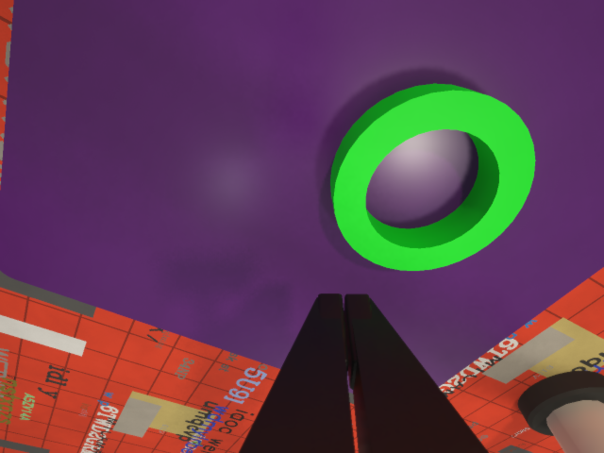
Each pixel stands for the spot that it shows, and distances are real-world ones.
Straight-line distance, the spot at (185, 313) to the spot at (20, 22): 212 millimetres.
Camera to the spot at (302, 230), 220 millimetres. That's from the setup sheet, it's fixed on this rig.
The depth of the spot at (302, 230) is 220 millimetres.
